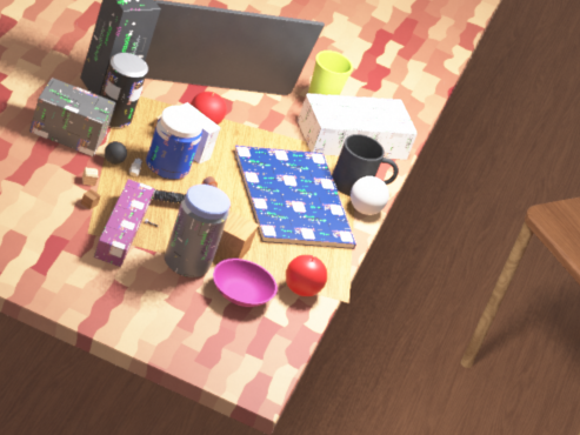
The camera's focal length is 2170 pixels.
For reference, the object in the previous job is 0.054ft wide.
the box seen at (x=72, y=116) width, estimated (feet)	0.4
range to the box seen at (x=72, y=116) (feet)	12.1
